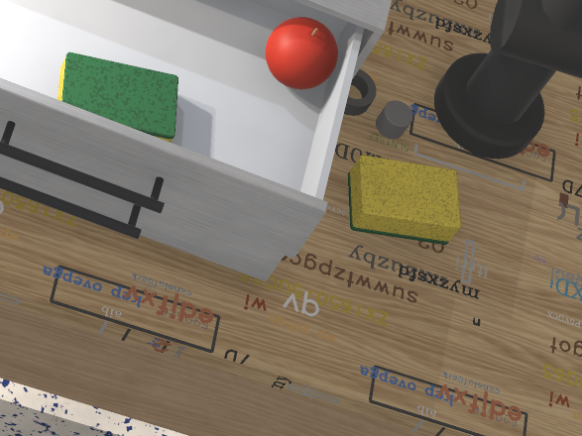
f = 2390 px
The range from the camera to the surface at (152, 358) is 11 ft.
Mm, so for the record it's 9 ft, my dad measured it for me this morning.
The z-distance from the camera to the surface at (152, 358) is 9 ft.
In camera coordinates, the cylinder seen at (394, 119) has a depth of 7 ft.
